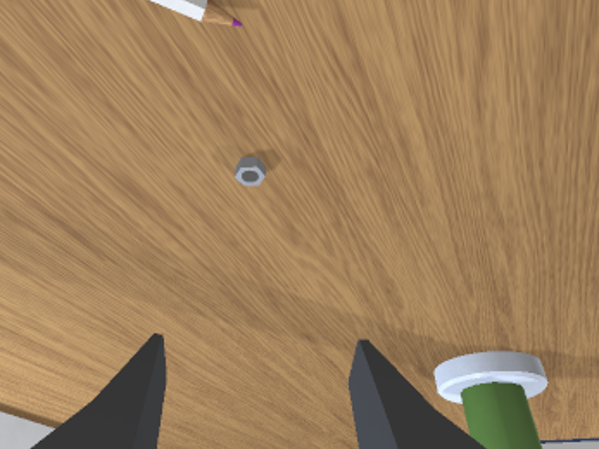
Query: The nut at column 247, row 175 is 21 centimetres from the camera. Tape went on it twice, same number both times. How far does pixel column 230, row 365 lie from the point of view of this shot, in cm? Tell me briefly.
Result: 41.3 centimetres from the camera.
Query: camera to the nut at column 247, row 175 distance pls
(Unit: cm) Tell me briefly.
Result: The stated value is 21 centimetres.
